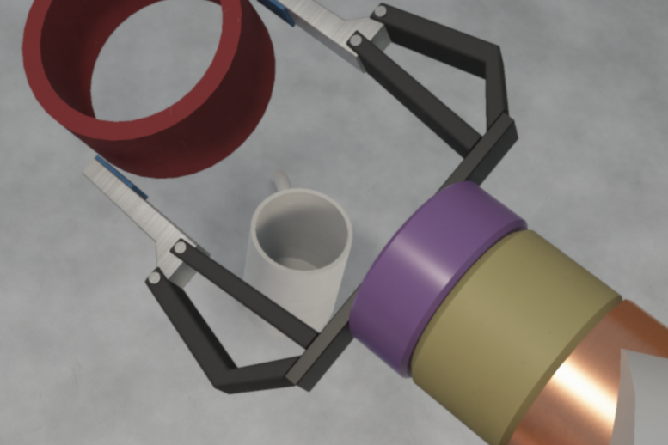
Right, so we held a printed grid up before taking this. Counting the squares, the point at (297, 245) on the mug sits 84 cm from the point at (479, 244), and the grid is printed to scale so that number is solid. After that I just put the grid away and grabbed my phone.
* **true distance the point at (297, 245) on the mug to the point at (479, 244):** 84 cm.
